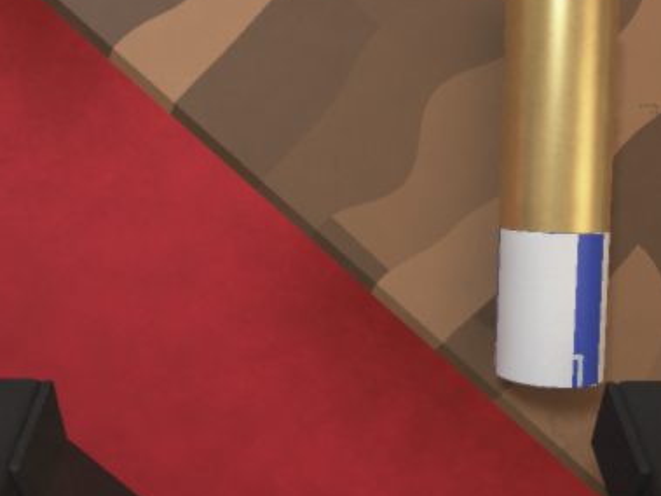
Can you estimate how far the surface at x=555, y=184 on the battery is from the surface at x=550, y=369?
About 3 centimeters.

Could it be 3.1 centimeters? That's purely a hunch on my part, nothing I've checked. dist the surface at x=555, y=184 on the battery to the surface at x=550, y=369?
About 3 centimeters.

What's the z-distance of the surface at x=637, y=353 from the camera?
About 15.9 centimeters.

